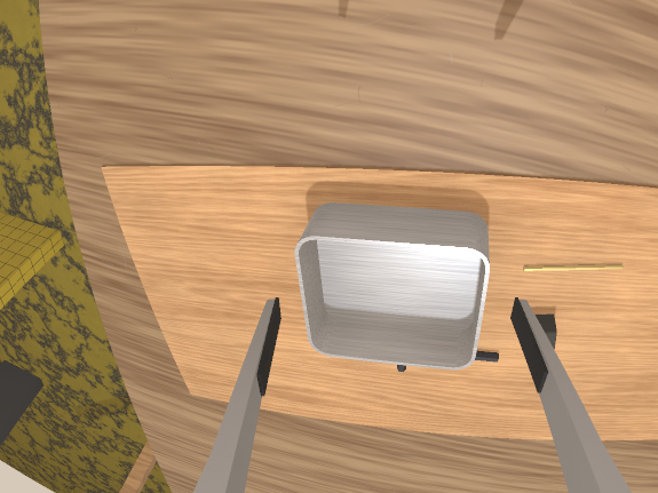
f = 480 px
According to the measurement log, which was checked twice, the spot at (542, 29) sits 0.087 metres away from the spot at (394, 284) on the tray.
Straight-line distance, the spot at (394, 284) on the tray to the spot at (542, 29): 0.087 metres.
